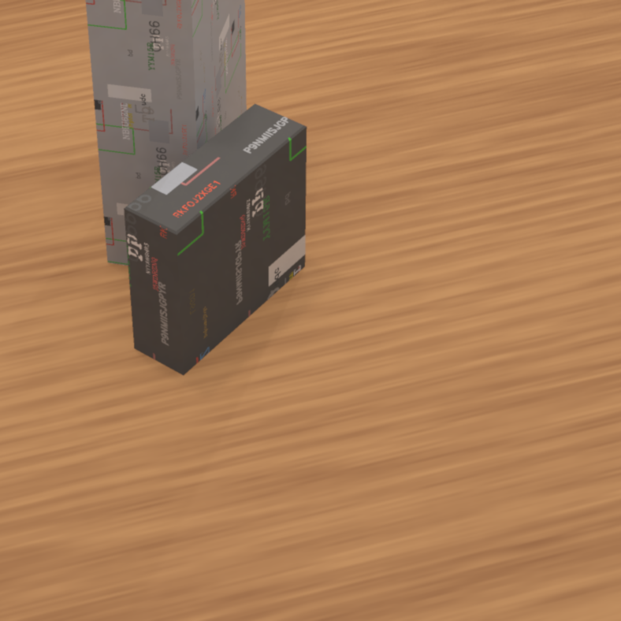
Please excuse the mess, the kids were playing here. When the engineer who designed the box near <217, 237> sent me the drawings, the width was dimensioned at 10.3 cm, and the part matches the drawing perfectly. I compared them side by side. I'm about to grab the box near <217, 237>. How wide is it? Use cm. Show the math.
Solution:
Actual size = 10.3 cm (given)
No estimate is needed, so the answer is 10.3 cm.
